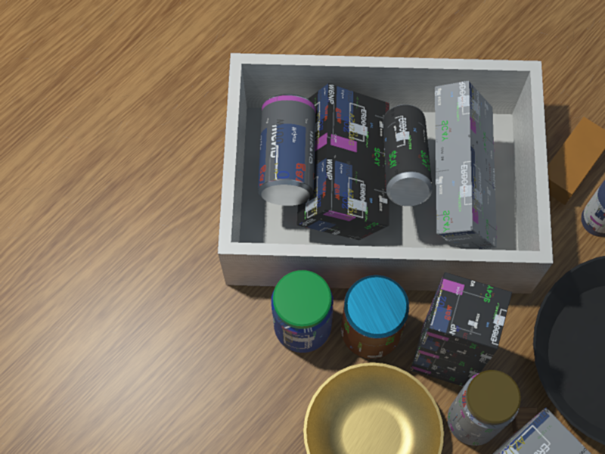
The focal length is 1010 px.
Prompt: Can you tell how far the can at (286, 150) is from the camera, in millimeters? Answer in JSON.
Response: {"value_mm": 1191}

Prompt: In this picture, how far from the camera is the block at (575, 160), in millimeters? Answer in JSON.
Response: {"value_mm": 1284}

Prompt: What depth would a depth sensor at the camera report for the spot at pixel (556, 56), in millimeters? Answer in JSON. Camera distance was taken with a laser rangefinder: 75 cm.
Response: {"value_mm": 750}

